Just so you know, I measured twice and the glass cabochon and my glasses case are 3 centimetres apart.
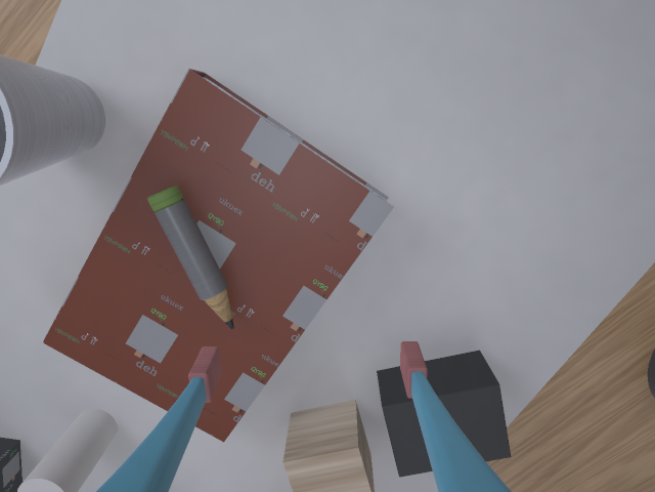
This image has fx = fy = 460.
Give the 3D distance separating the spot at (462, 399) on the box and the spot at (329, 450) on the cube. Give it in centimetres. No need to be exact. 9 centimetres
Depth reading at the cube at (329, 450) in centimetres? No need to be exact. 29 centimetres
